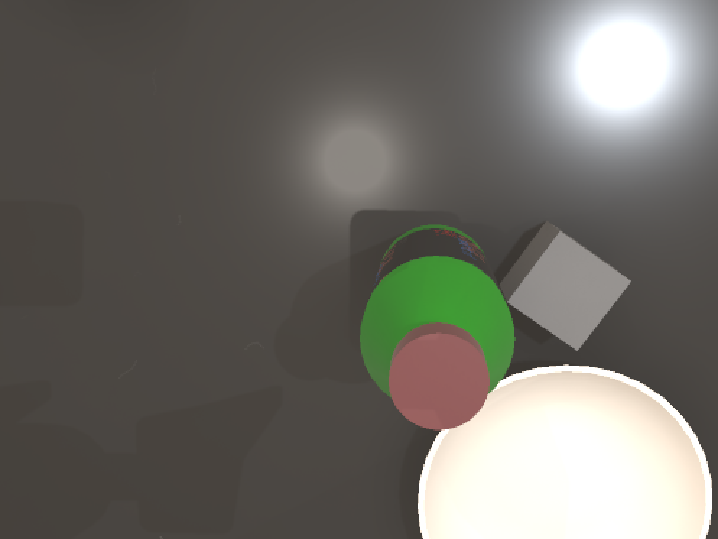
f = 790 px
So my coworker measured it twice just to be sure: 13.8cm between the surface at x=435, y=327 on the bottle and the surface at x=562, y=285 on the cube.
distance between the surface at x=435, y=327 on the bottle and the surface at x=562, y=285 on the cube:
13.8cm
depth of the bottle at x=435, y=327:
26.4cm
